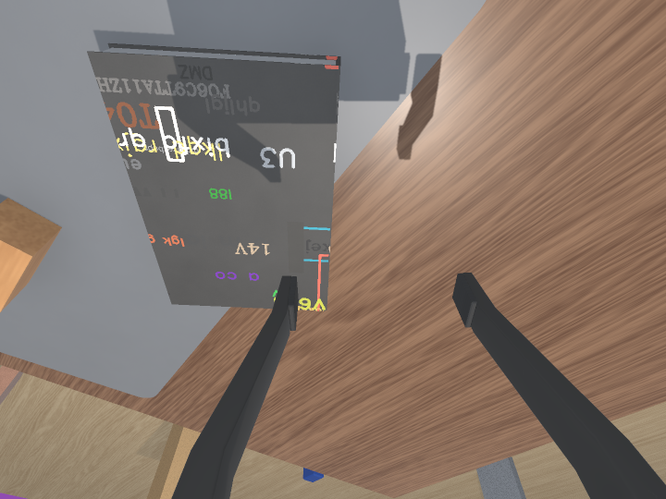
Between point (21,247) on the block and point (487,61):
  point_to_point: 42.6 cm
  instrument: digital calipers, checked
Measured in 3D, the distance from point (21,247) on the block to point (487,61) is 42.6 cm.
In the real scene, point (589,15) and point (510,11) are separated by 5.5 cm, point to point.
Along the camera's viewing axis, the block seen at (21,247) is 33.3 cm out.
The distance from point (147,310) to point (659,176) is 55.1 cm.
